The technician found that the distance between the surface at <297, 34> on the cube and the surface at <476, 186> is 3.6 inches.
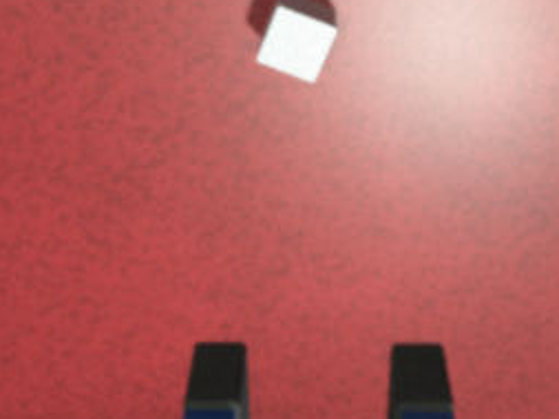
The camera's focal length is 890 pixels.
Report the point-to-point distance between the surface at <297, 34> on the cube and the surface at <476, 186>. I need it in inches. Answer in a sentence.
It's 3.6 inches.

